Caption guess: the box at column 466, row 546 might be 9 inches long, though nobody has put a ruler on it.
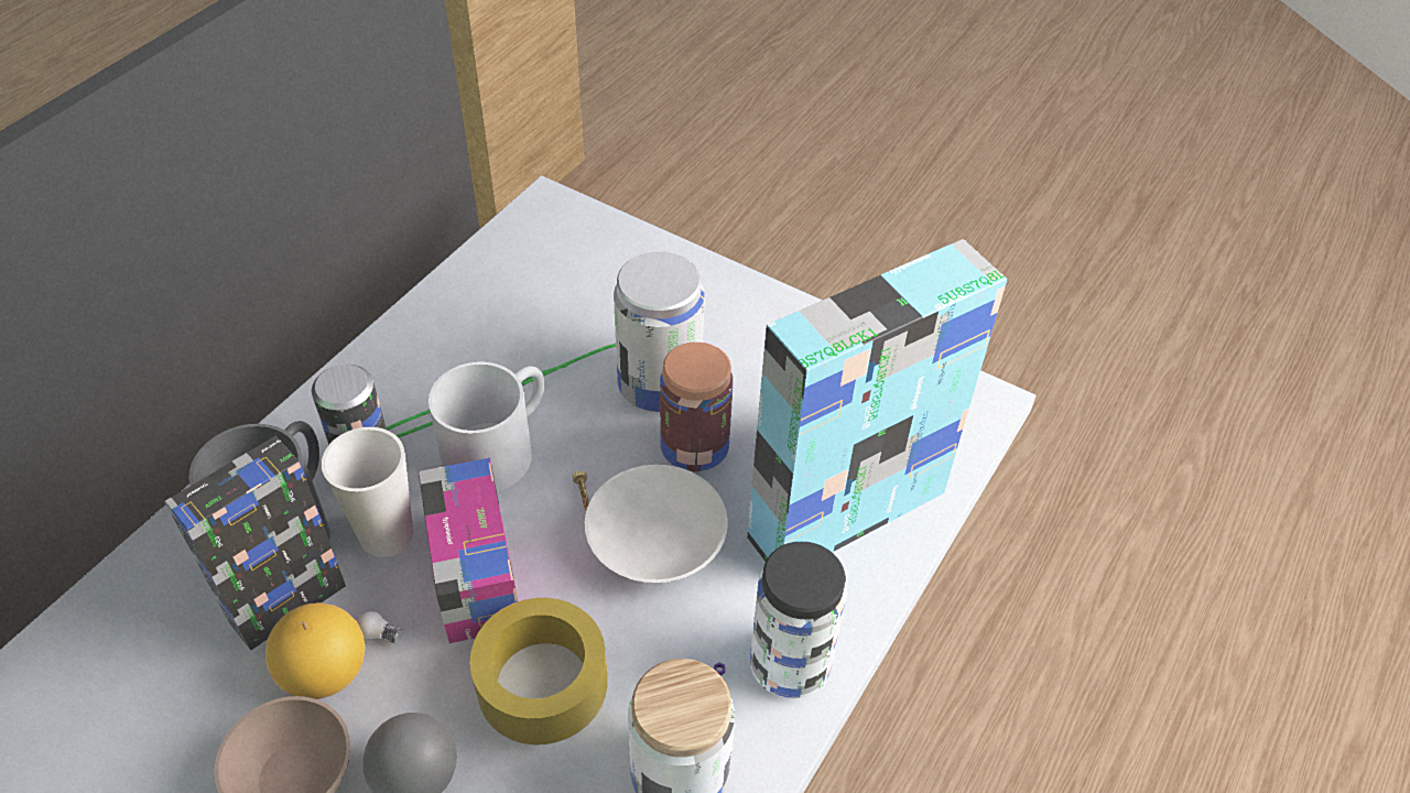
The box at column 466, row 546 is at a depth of 40.1 inches.
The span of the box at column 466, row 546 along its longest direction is 5.7 inches.
